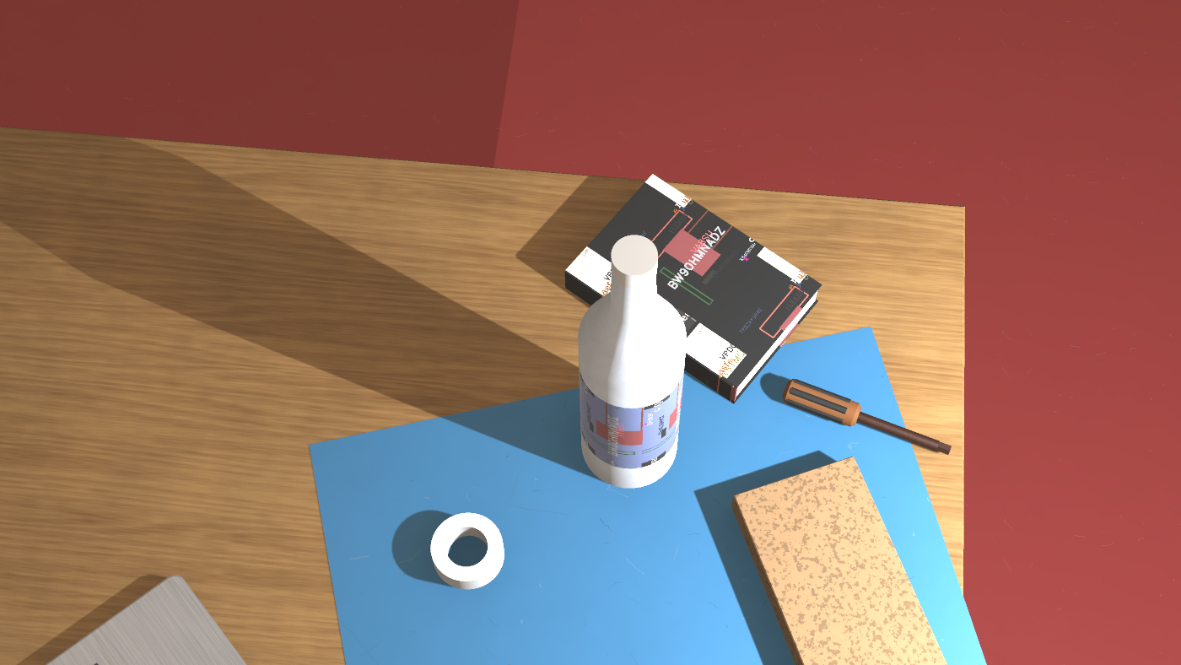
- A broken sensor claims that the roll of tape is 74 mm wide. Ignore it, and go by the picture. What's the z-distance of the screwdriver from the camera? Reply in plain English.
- Looks like 1356 mm.
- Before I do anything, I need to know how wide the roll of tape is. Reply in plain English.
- Probably around 54 mm.
